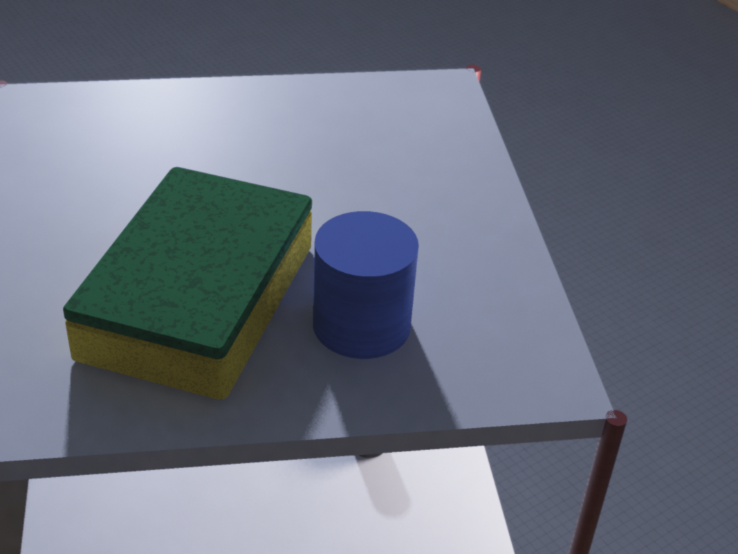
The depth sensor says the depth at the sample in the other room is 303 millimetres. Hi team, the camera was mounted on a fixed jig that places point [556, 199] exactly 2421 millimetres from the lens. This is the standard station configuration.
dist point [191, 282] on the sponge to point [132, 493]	210 millimetres
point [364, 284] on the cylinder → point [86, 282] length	103 millimetres
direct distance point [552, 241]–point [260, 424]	1956 millimetres
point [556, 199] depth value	2421 millimetres
